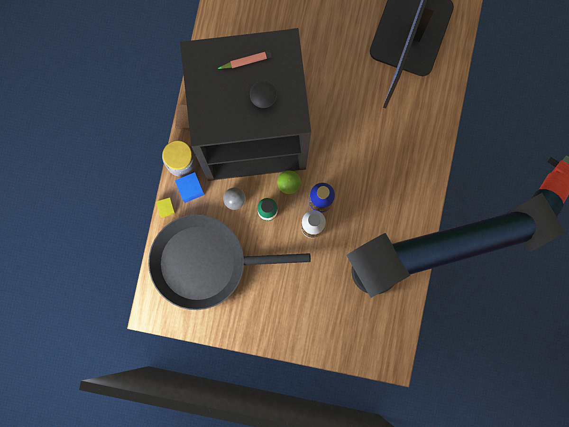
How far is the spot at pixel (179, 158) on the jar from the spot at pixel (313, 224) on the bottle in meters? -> About 0.38m apart.
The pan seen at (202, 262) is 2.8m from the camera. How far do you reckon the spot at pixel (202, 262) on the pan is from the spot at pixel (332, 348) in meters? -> 0.4m
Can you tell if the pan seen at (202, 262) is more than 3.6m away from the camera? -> no
